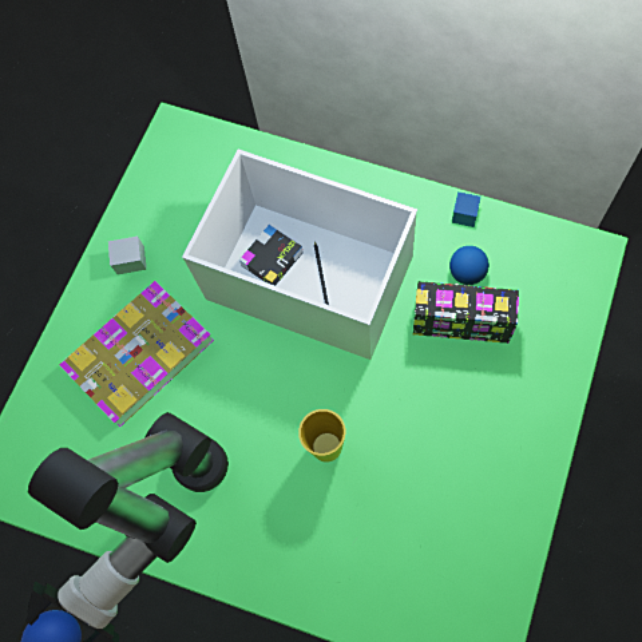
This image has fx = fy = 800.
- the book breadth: 0.2 m
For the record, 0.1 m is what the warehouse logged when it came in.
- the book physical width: 0.1 m
